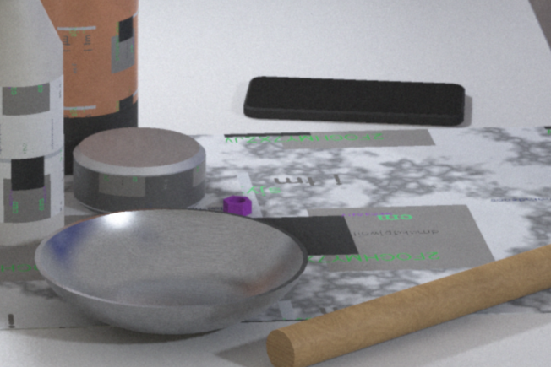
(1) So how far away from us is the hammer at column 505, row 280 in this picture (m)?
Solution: 1.76 metres.
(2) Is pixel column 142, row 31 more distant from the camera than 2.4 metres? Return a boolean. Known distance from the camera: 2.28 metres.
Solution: False
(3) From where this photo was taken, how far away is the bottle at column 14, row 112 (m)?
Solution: 1.83 metres.
